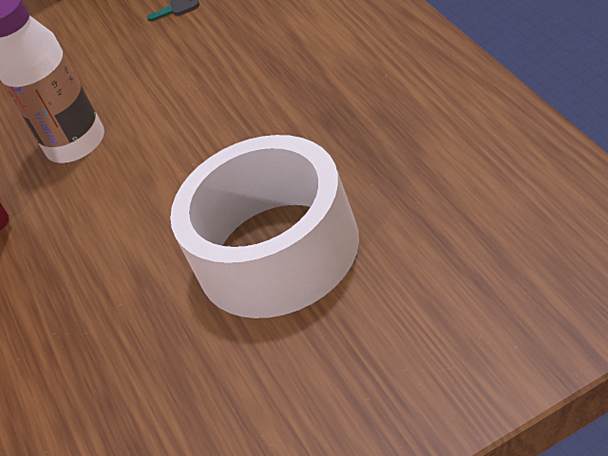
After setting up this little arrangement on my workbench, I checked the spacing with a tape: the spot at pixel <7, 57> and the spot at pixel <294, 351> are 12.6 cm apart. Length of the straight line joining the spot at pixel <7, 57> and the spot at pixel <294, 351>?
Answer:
12.6 cm
